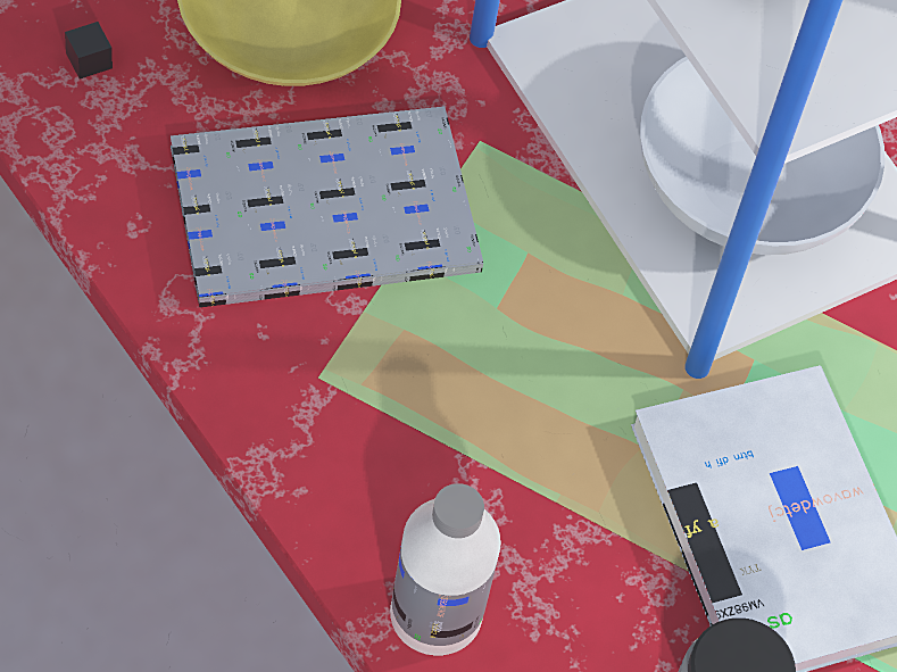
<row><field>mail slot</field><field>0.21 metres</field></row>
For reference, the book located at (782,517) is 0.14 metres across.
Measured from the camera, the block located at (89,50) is 1.77 metres away.
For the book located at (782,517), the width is 0.14 metres.
